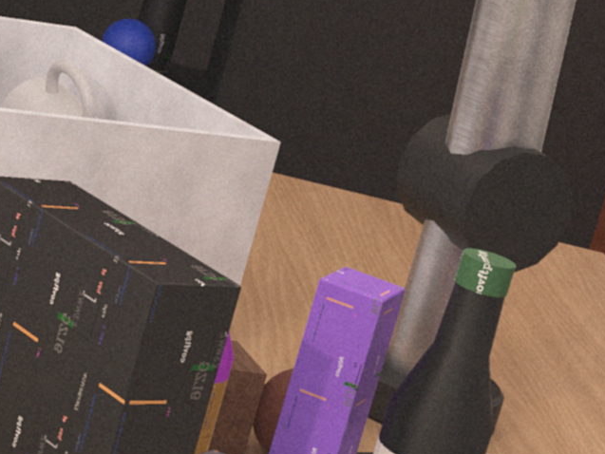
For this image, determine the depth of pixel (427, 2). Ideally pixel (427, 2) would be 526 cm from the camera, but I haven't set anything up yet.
425.3 cm from the camera.

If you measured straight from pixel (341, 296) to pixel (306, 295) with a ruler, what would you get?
They're about 69.9 cm apart.

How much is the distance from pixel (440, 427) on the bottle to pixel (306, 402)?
Somewhere around 8.4 cm.

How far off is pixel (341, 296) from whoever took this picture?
129.1 cm from the camera.

